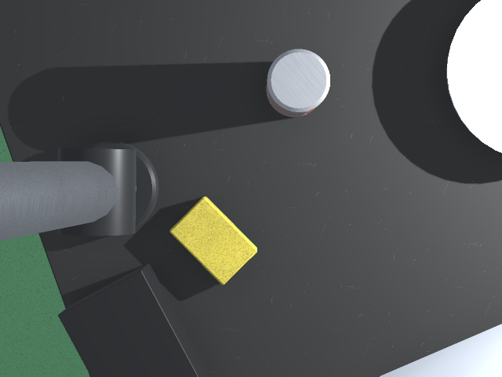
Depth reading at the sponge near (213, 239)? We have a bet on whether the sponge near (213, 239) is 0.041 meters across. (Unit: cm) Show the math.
True span: about 5.9 cm
Endpoints: (196, 258), (232, 222)
Span in pixels = sqrt((232 - 196)^2 + (258 - 222)^2) = 51 px
Focal length: about 910 px
Distance from the camera = focal length * true span / span in pixels = 910 * 5.9 / 51 = 105.3 cm
